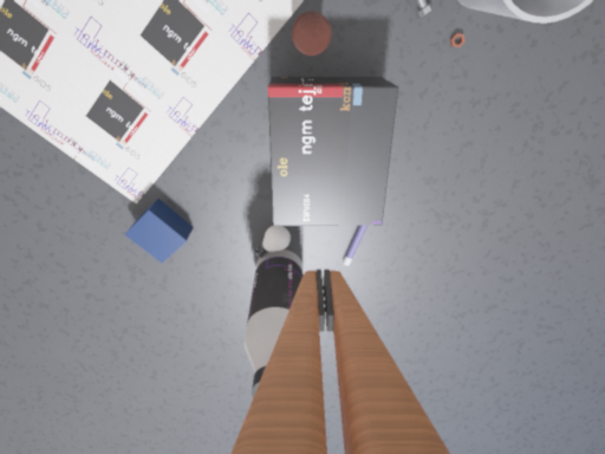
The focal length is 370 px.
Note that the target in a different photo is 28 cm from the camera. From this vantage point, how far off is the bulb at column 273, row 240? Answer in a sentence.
Relative to the camera, the bulb at column 273, row 240 sits at a depth of 36.5 cm.

